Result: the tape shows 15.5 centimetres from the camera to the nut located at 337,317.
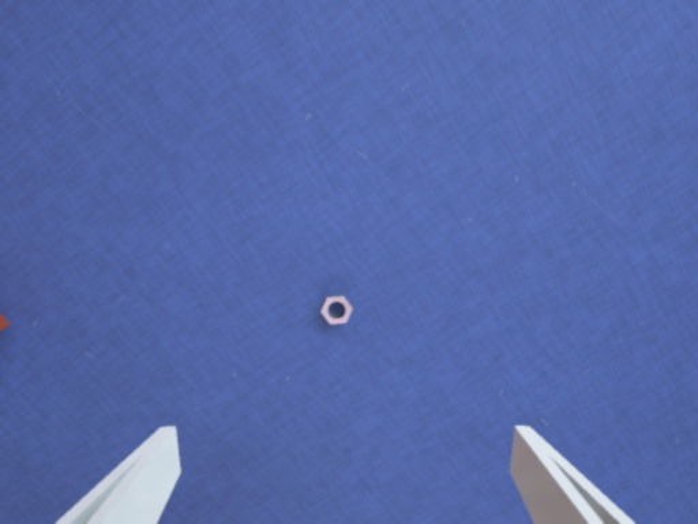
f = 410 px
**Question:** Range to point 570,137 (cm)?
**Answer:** 14.7 cm

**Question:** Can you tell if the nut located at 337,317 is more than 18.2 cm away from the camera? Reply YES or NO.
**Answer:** NO

